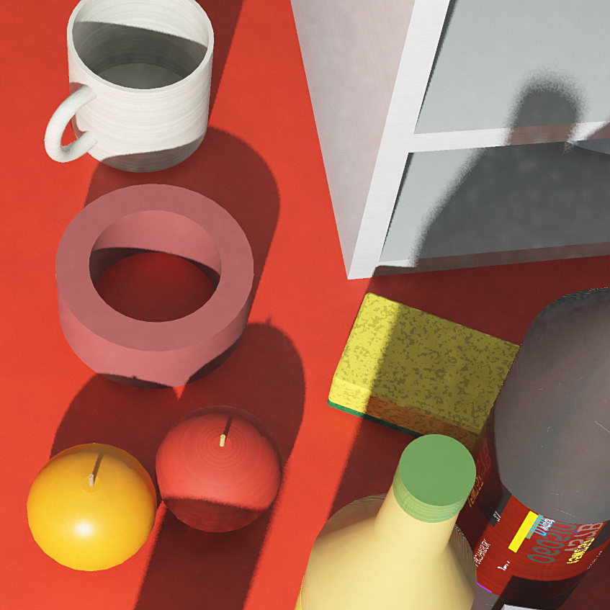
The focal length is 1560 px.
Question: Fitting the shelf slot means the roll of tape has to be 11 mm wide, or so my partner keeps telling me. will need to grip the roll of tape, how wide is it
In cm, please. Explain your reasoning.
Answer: Depth: about 90.0 cm
Endpoints: (57, 286), (251, 286)
Apparent size = 251 - 57 = 194 px
True size = depth * apparent size / focal length = 90.0 * 194 / 1560 = 11.2 cm
